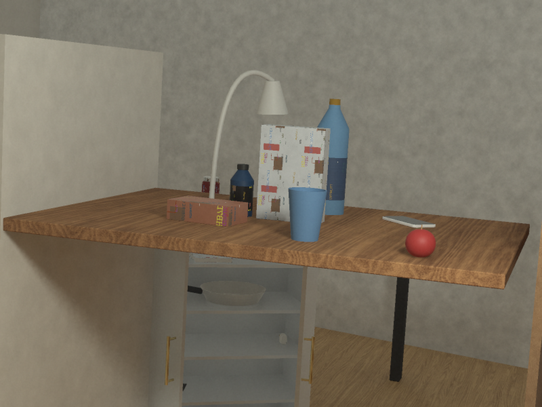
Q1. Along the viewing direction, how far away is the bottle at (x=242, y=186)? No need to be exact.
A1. approx. 247 cm

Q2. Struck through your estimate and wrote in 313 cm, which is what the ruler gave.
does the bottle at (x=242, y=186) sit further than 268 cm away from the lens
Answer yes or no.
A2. yes

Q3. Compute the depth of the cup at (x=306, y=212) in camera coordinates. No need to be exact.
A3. approx. 270 cm

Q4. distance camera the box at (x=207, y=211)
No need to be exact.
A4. approx. 293 cm

